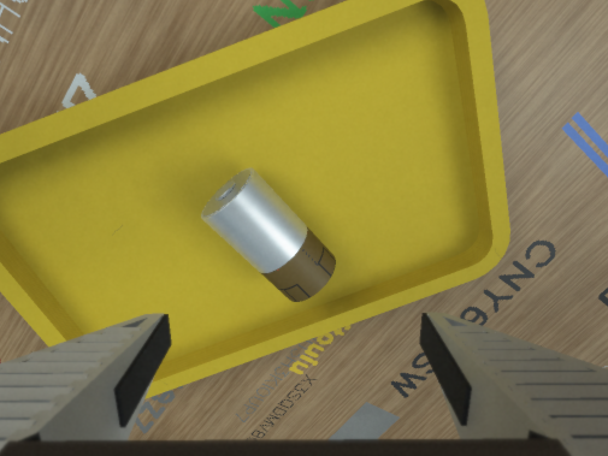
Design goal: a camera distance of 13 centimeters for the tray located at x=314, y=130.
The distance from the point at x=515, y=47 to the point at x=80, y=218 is 18 centimeters.
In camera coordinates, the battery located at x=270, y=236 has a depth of 14 centimeters.
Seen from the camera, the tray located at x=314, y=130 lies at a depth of 15.1 centimeters.
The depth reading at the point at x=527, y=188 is 17.9 centimeters.
